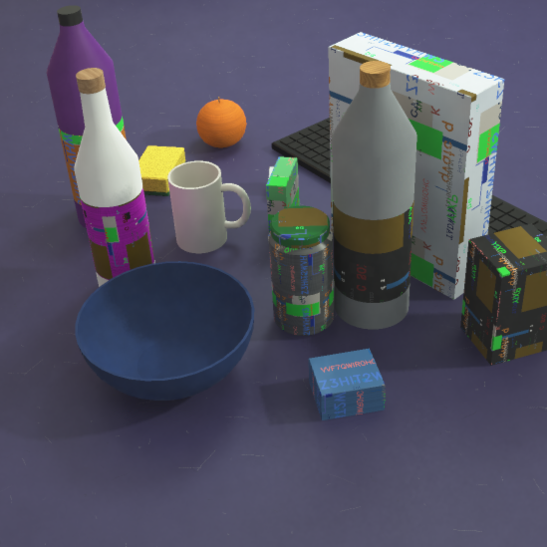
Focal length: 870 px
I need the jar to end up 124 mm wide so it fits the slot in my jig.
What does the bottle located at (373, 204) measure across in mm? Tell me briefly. Maybe 85 mm.
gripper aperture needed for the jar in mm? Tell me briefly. roughly 67 mm
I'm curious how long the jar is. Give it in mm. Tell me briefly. close to 150 mm
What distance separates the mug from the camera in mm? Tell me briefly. Close to 1131 mm.
